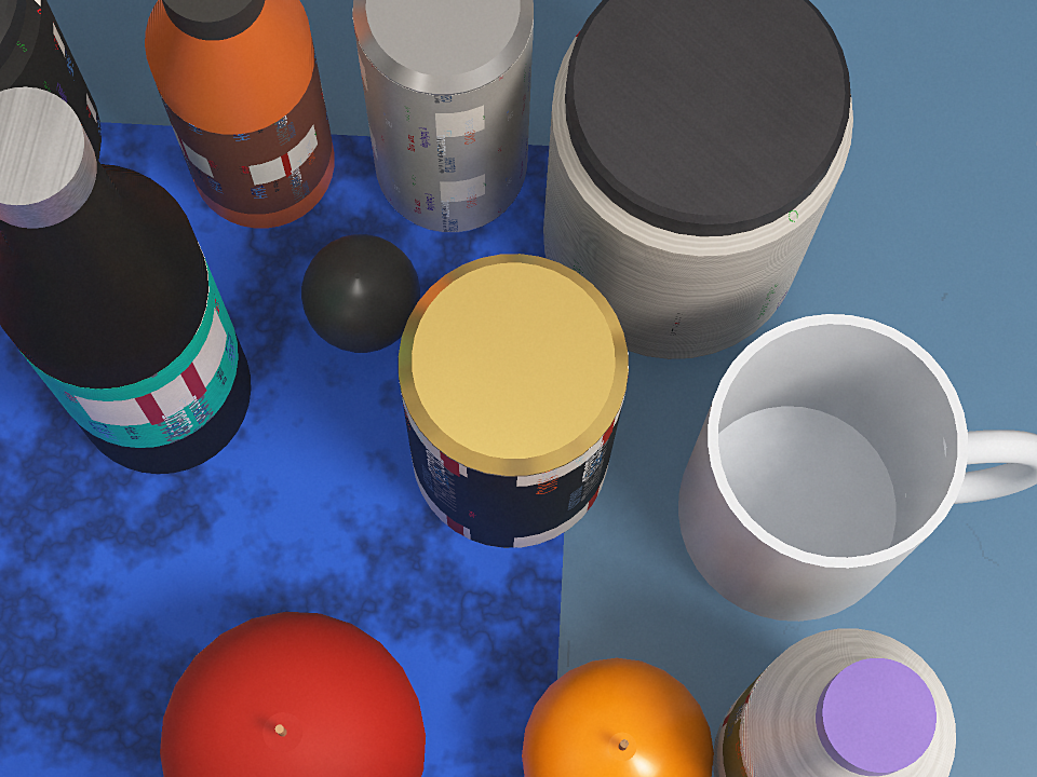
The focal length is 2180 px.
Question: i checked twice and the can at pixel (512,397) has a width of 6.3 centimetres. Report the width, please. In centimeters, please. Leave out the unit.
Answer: 6.3

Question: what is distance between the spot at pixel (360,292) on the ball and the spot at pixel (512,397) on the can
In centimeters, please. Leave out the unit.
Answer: 11.2

